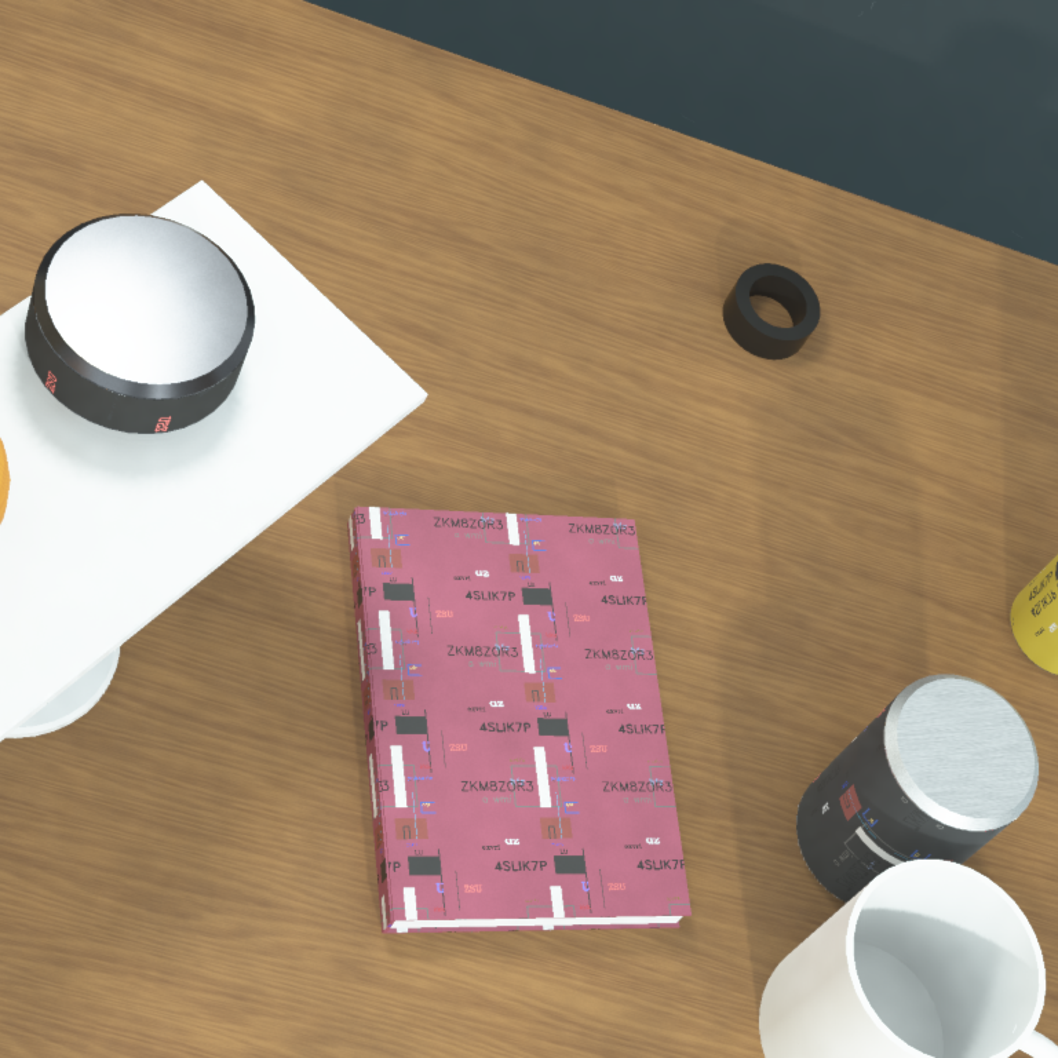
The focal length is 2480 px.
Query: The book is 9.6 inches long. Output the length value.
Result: 9.6 inches
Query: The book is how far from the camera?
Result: around 53.6 inches
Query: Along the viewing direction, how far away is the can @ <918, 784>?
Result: around 51.1 inches
